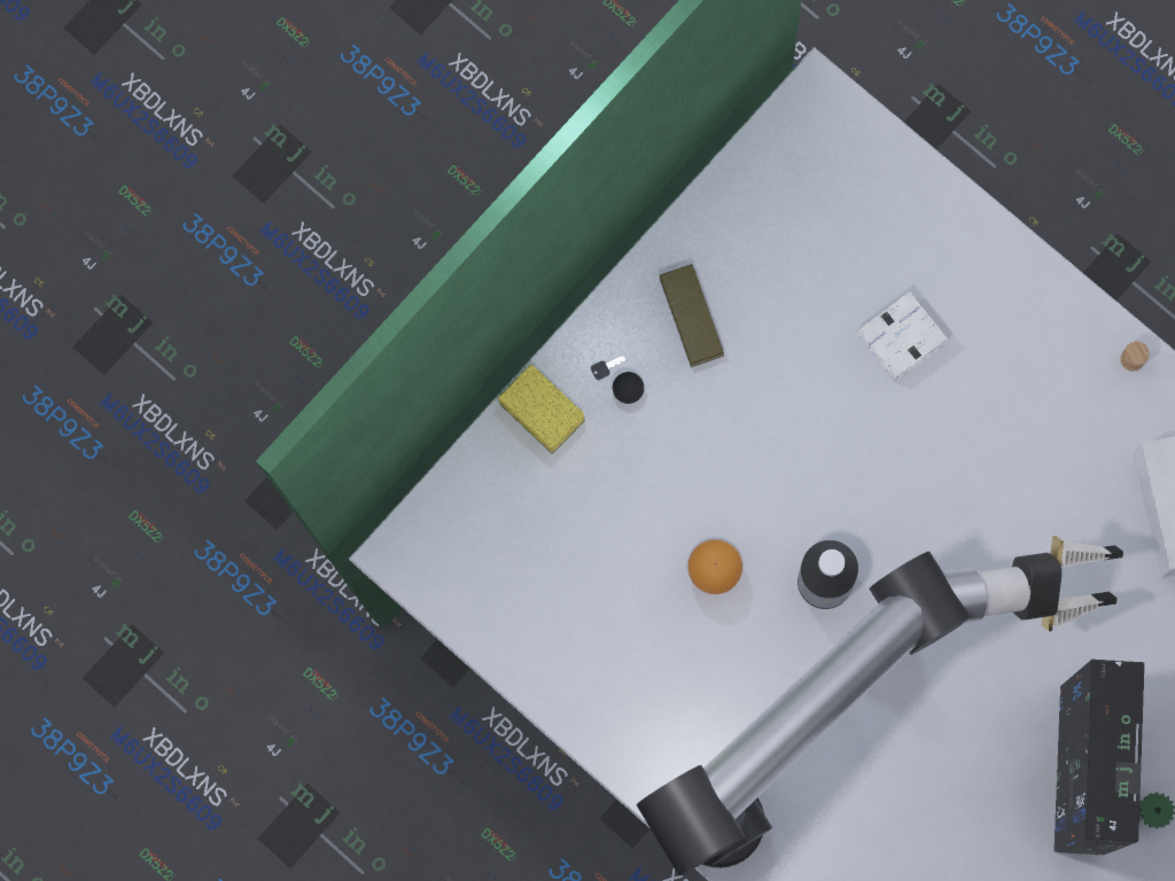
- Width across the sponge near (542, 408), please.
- I'd say 0.06 m.
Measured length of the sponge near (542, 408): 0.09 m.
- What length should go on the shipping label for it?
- You said it's 0.09 m.
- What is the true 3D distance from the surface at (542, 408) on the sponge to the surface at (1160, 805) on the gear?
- I get 0.83 m.
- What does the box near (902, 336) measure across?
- 0.08 m
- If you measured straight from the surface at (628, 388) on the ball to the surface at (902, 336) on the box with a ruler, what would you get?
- It comes to 0.32 m.
